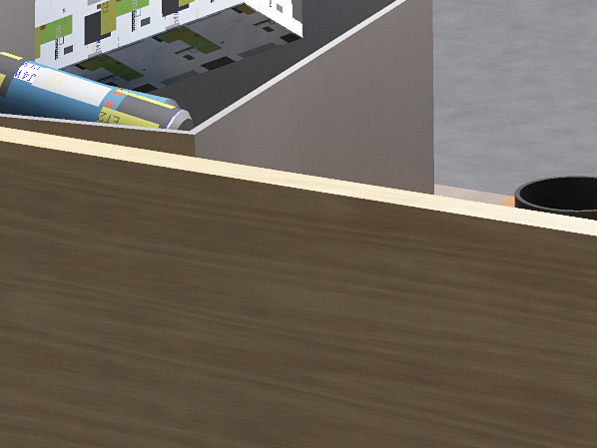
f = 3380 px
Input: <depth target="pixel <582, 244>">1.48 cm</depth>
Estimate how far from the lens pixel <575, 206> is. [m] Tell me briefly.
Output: The camera is 2.18 m from pixel <575, 206>.
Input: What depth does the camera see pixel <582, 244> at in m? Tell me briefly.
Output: I think there's been a mix-up: it looks like 1.48 m, not 1.48 cm.
